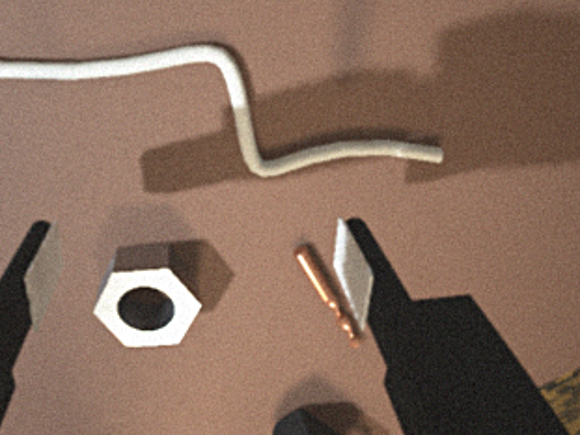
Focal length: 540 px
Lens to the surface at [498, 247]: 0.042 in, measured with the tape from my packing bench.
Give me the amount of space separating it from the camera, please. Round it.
0.042 in can't be right. It looks like about 10 in.

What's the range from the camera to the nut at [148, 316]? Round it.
9 in

